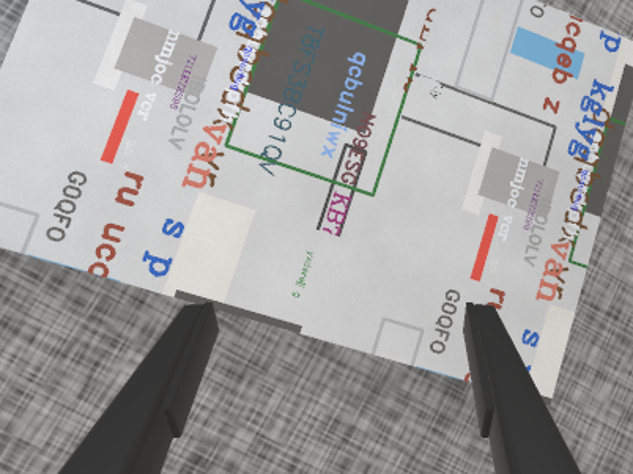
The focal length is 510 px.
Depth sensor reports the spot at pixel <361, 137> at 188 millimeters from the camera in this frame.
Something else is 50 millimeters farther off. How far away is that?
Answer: It works out to 238 millimeters.
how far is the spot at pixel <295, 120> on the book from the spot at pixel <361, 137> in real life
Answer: It comes to 25 millimeters.
